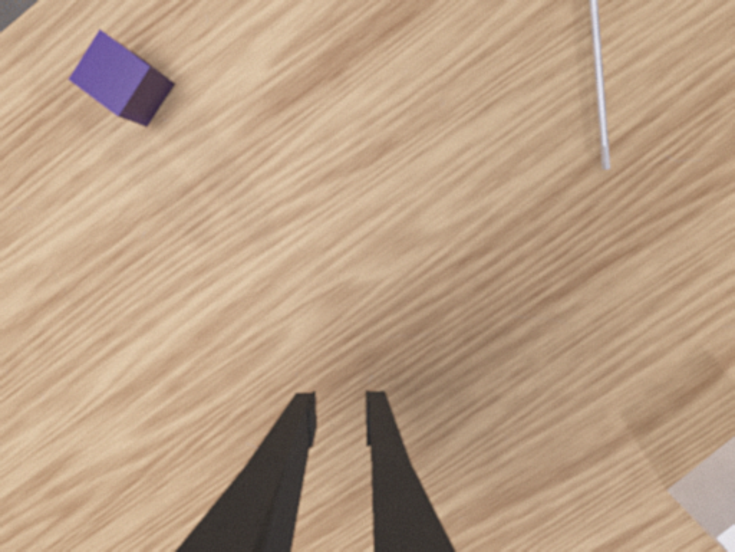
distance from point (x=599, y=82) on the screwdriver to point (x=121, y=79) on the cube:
0.195 m
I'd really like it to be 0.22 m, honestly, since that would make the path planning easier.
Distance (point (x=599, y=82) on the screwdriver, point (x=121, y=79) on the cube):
0.195 m
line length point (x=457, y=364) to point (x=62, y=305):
0.19 m
